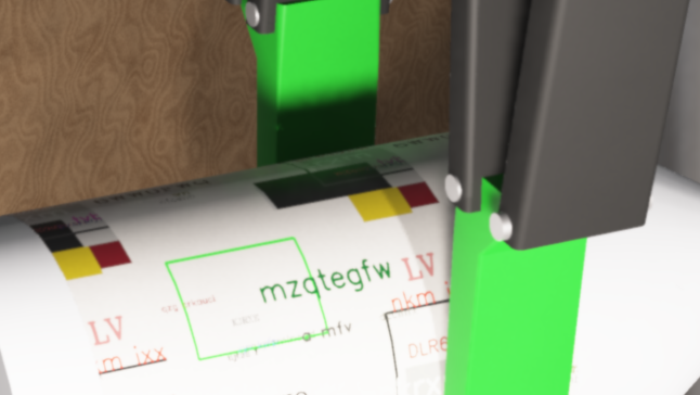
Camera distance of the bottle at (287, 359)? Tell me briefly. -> 22 inches or so.
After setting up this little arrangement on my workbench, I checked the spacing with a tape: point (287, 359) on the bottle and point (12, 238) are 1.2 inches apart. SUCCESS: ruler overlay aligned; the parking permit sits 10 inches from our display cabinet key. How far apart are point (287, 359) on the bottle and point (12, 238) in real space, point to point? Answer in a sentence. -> You said it's 1.2 inches.
